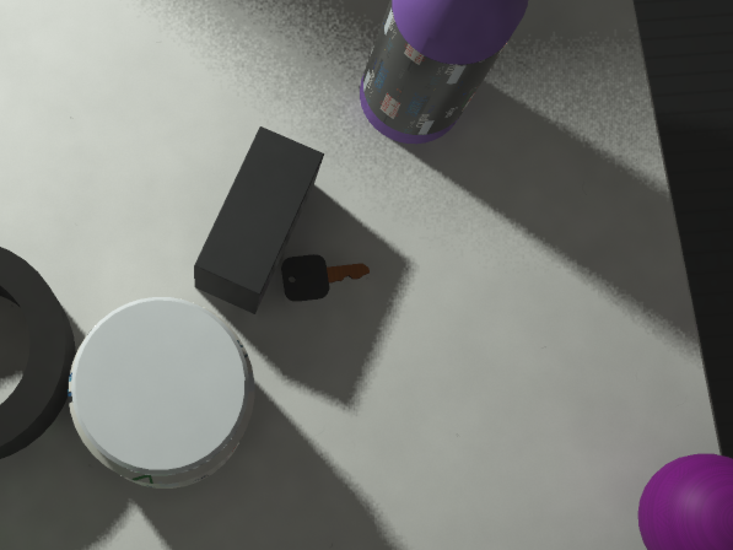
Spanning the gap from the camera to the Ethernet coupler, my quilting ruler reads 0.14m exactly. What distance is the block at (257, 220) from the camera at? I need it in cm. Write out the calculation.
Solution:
Real size ≈ 3.8 cm
Edges: (223, 204), (290, 234)
Size in pixels = √((290 - 223)² + (234 - 204)²) = 73 px
Focal length ≈ 1100 px
Depth = focal length × real size / size in pixels = 1100 × 3.8 / 73 = 57.3 cm
